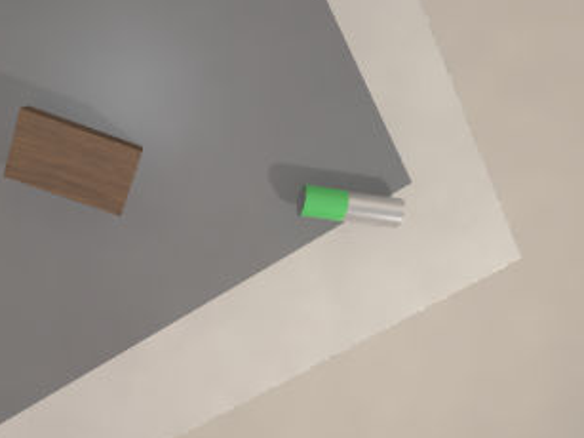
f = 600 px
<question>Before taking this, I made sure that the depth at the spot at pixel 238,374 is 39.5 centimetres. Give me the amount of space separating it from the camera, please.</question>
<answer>39.5 centimetres.</answer>
